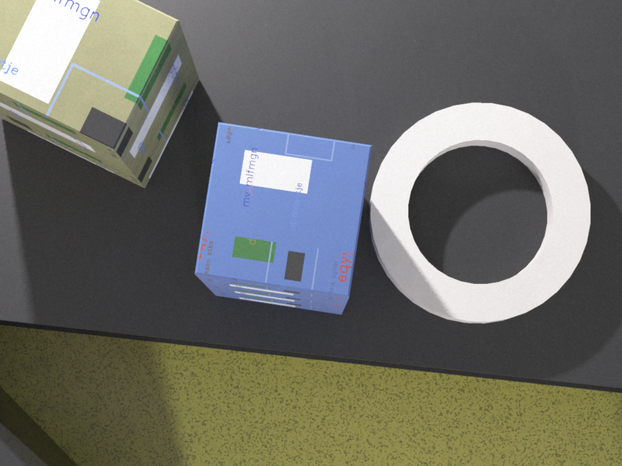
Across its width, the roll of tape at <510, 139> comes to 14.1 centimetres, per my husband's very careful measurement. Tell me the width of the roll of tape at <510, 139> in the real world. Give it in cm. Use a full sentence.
For the roll of tape at <510, 139>, the width is 14.1 cm.
